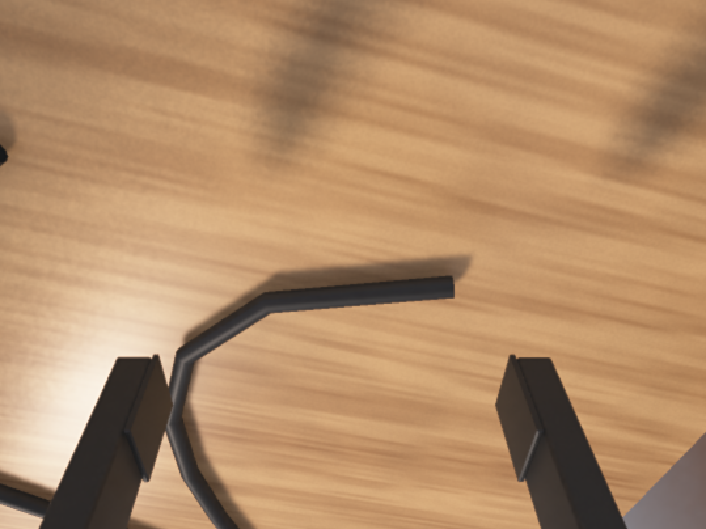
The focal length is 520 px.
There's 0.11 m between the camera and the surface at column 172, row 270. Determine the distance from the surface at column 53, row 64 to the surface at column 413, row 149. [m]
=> roughly 0.064 m
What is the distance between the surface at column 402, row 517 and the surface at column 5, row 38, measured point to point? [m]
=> roughly 0.156 m
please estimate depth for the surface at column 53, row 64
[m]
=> roughly 0.087 m
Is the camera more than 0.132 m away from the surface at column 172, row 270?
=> no
